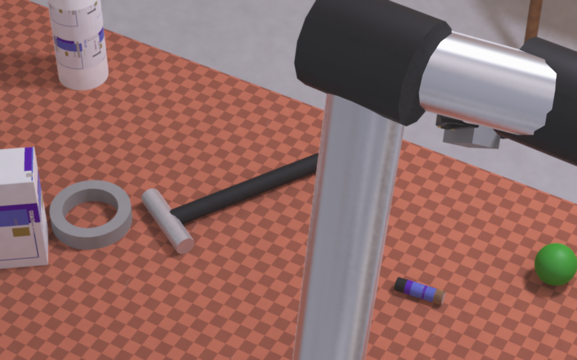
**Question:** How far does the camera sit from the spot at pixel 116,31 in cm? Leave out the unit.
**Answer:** 343

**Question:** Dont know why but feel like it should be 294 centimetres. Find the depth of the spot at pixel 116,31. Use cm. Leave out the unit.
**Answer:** 343

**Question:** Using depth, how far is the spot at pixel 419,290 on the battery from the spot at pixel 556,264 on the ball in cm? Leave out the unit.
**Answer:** 18

